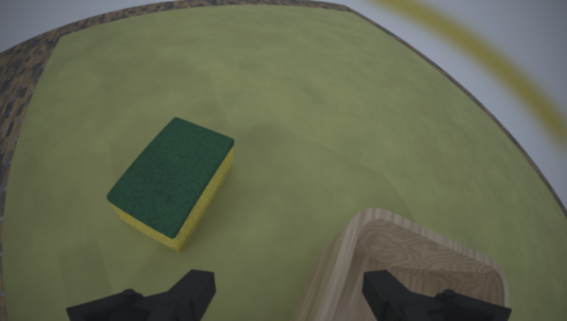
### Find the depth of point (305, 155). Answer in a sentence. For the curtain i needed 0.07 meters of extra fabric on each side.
It's about 0.242 meters away.

